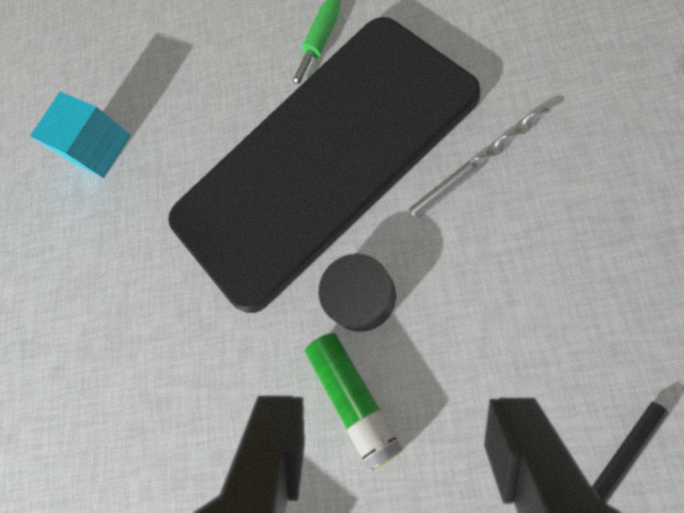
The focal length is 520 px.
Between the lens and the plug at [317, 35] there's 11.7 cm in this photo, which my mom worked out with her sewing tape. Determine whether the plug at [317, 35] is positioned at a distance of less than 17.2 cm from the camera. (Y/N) Y
